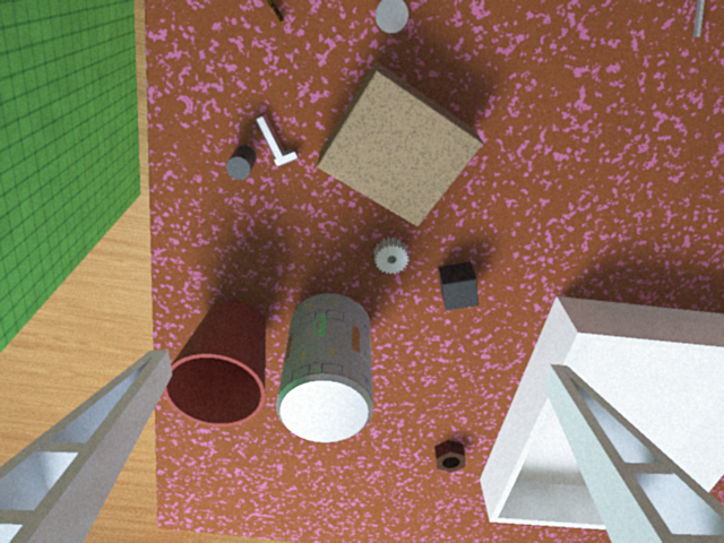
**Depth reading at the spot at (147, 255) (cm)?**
151.2 centimeters.

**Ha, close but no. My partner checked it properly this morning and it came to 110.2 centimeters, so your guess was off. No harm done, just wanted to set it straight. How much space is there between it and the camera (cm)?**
110.2 centimeters.

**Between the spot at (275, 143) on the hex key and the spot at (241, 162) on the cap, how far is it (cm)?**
2.2 centimeters.

